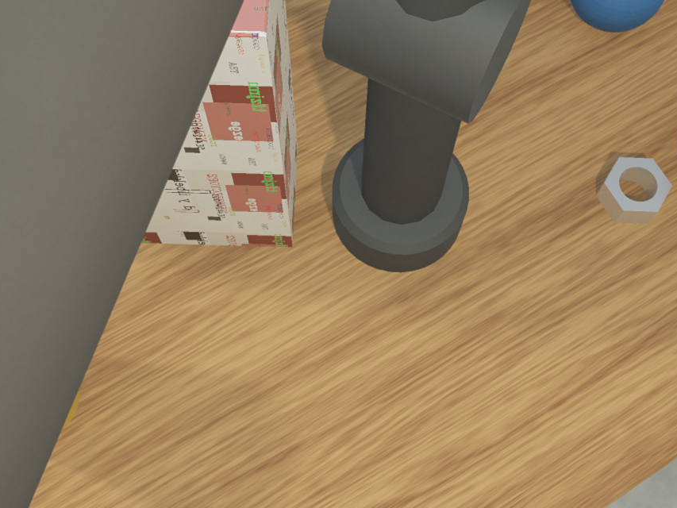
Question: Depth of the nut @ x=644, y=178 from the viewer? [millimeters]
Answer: That's 491 mm.

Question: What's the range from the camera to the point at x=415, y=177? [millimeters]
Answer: I'd estimate 401 mm.

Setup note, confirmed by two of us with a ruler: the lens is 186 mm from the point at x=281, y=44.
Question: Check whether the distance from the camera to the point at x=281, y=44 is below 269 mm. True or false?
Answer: true

